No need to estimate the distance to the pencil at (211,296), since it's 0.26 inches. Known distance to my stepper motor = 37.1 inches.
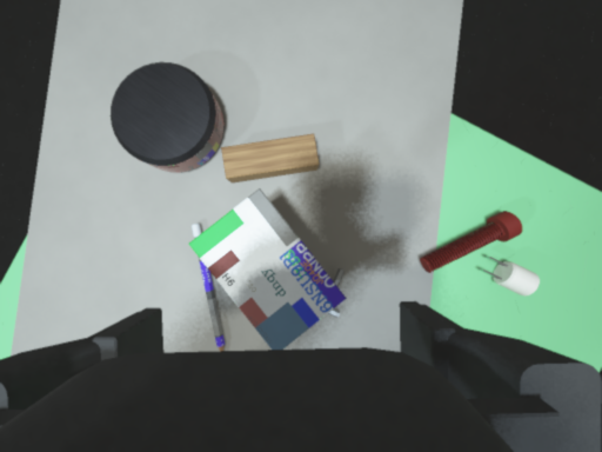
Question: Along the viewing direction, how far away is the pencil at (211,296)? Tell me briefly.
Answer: Roughly 10 inches. The 0.26 inches figure must have the wrong number or unit.

